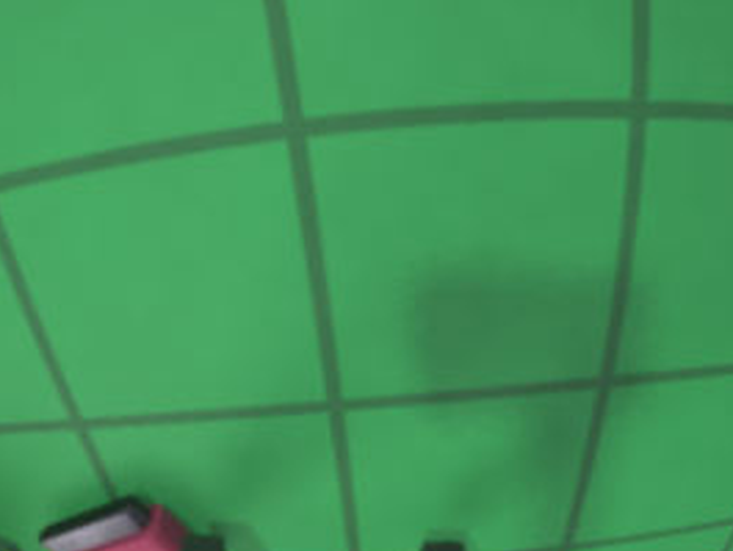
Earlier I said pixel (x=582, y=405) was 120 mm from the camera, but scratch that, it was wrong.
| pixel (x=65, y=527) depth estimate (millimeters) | 121 |
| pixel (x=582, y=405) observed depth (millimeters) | 116 |
